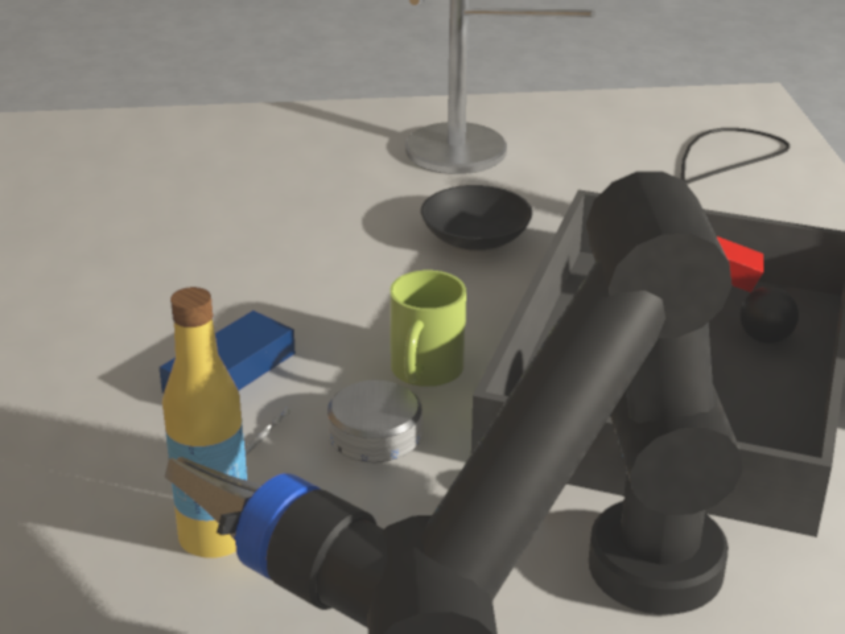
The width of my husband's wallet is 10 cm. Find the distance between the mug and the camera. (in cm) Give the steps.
Physical size ≈ 6.9 cm
Edge pixels: (391, 328), (464, 328)
Size in the image = 464 - 391 = 73 px
Focal length ≈ 1380 px
Depth = focal length · physical size / size in the image = 1380 · 6.9 / 73 = 130.4 cm
